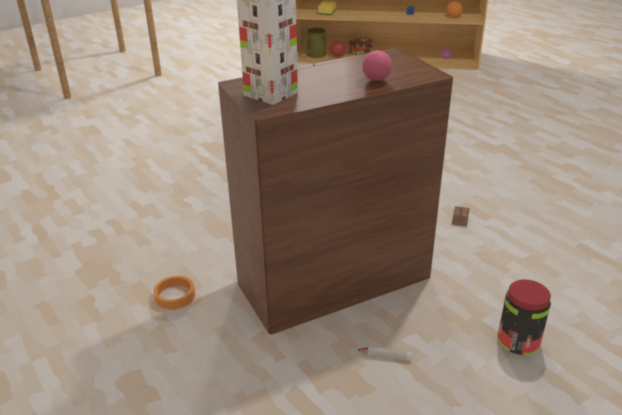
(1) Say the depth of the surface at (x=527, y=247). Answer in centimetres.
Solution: 159.9
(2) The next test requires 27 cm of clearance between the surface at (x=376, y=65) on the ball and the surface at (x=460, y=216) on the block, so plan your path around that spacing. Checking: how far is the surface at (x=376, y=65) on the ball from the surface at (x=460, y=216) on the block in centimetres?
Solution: 62.6
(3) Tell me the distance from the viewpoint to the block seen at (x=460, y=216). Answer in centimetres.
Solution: 166.7
